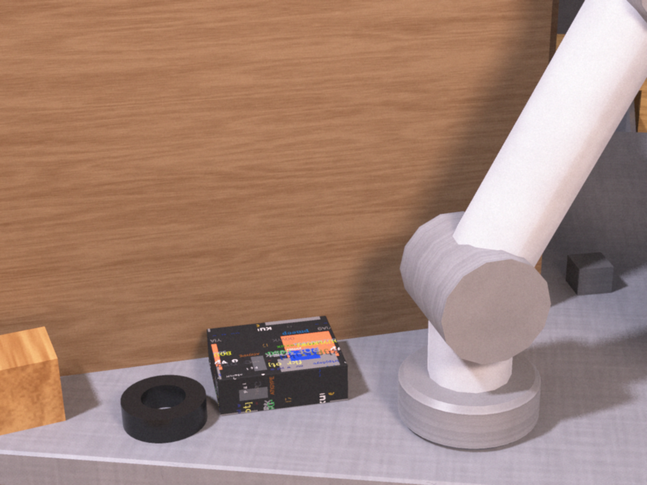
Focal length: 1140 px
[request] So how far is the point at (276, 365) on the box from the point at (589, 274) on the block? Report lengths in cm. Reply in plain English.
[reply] Approximately 30.9 centimeters.
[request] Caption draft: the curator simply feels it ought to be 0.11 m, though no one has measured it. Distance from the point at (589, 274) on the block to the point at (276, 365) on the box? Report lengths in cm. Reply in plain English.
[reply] It's about 30.9 centimeters.
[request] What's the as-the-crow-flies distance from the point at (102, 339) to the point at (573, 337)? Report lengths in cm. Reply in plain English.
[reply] I'd say 37.3 centimeters.
